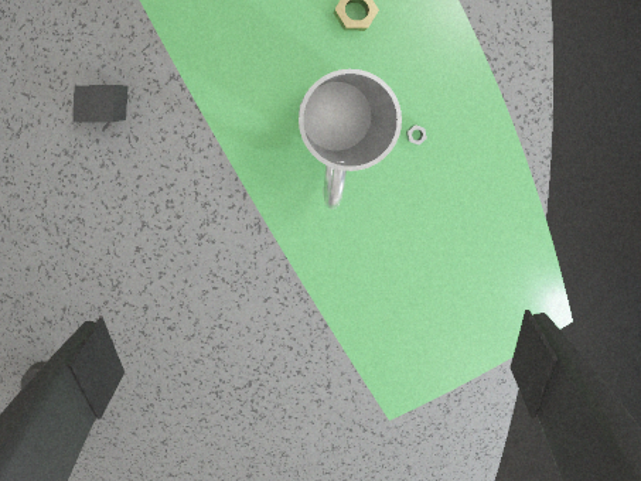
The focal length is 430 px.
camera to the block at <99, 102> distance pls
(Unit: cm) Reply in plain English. 32 centimeters, roughly.
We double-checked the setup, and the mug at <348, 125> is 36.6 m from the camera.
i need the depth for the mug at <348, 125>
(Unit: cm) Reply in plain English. That 36.6 m doesn't fit this picture. I'd estimate 36.6 centimeters.
